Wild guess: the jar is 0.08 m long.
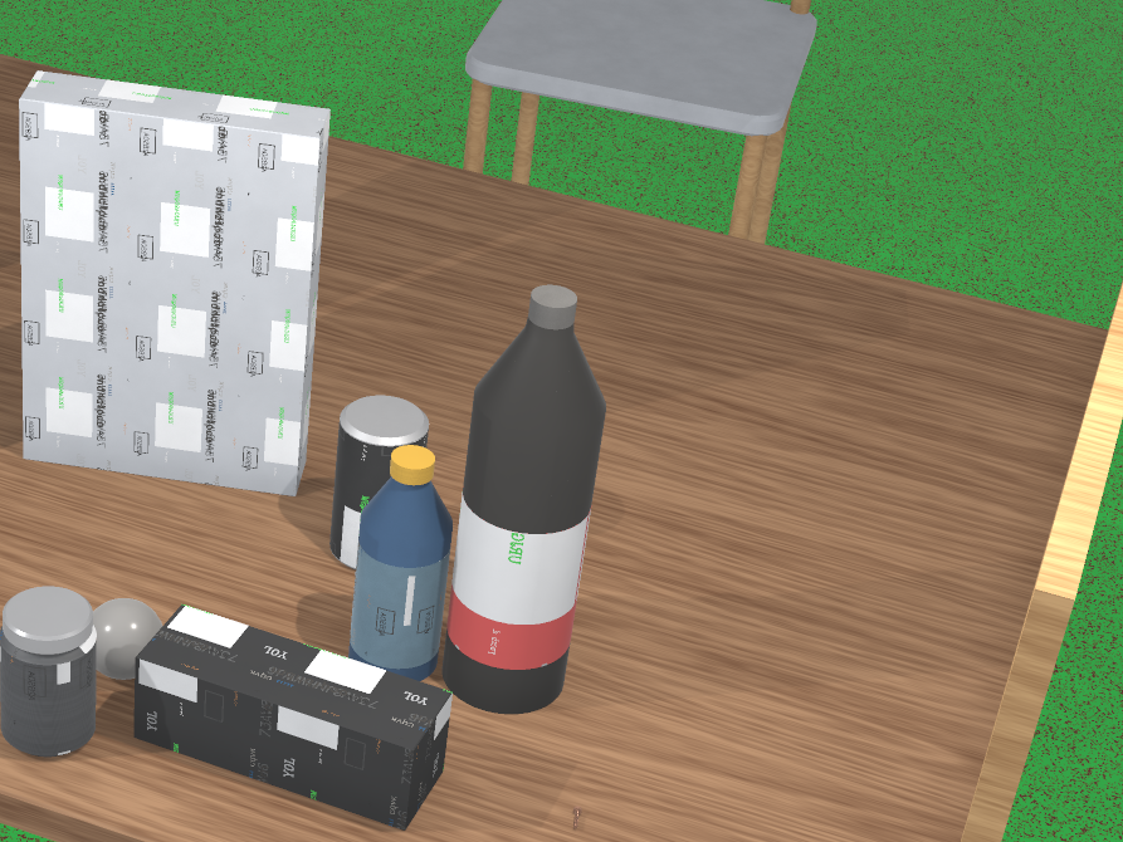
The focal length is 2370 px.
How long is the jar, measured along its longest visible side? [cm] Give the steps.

Distance from the camera ~ 156.1 cm
Edge pixels: (47, 587), (47, 755)
Size in pixels = 755 - 587 = 168 px
Real size = distance from the camera * size in pixels / focal length = 156.1 * 168 / 2370 = 11.1 cm
